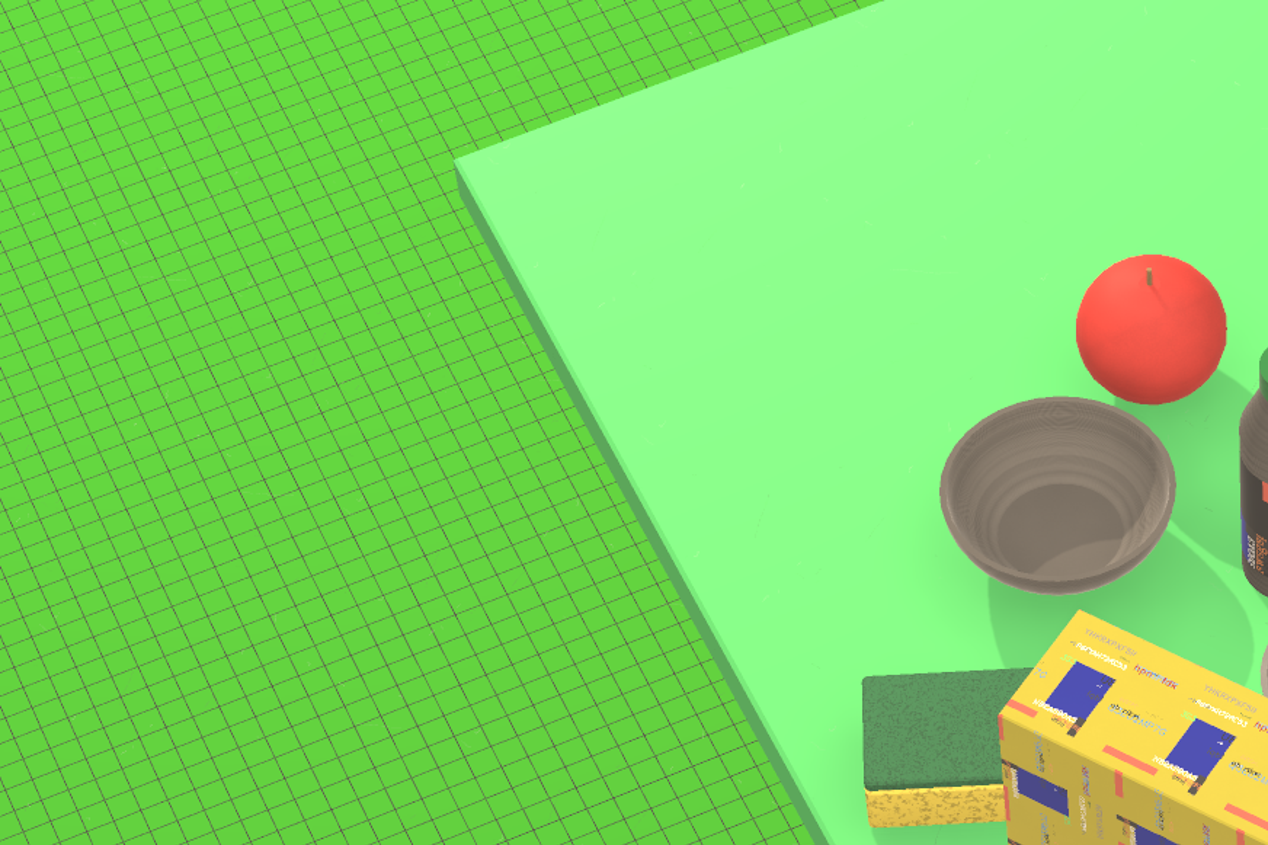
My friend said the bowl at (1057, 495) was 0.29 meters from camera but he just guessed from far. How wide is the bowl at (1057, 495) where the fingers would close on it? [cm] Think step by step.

Distance: about 246.7 cm
Opposite edges: (940, 495), (1174, 495)
Size in pixels = 1174 - 940 = 234 px
Focal length: about 5450 px
True size = distance * size in pixels / focal length = 246.7 * 234 / 5450 = 10.6 cm
